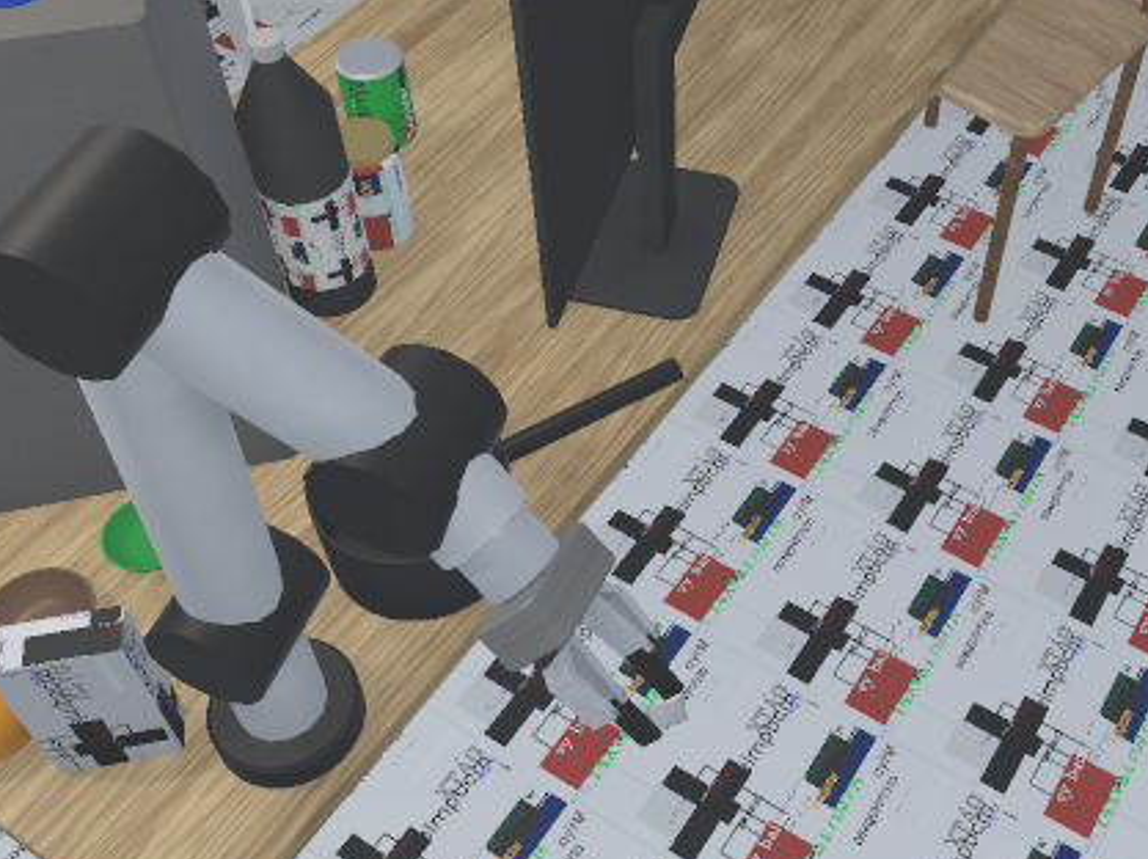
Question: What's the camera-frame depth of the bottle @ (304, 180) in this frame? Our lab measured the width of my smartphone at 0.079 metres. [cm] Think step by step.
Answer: Physical span: about 8.4 cm
Edges: (254, 183), (344, 160)
Span in pixels = sqrt((344 - 254)^2 + (183 - 160)^2) = 93 px
Focal length: about 1420 px
Depth = focal length * physical span / span in pixels = 1420 * 8.4 / 93 = 128.3 cm
